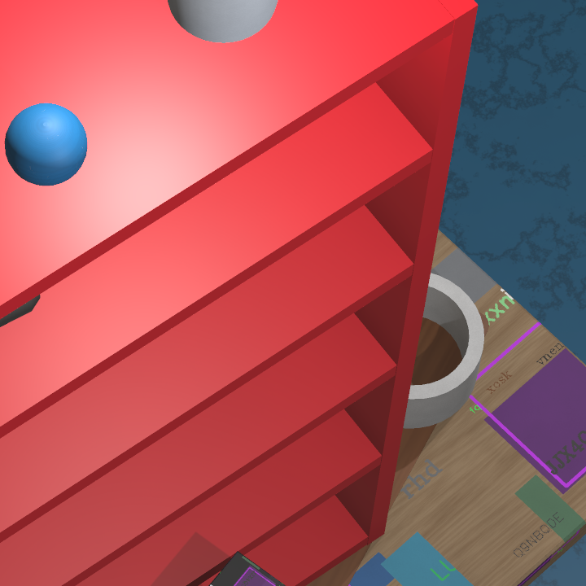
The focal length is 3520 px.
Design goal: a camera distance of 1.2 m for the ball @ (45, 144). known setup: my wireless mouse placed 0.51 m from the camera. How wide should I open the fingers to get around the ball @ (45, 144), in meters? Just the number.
0.04
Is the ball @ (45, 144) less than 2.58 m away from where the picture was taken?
Yes.
